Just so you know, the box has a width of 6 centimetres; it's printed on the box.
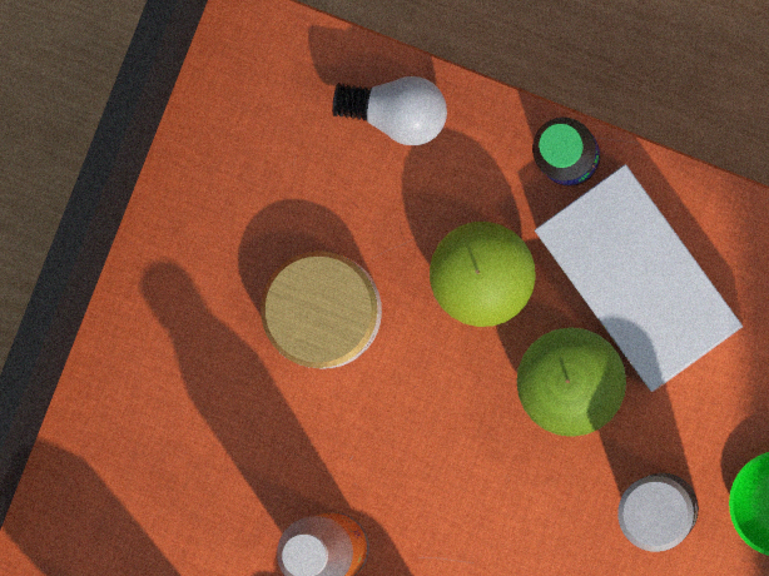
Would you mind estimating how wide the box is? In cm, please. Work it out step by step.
Actual size: about 6.0 cm (from the question)
There's nothing to calculate: the width is 6.0 cm.
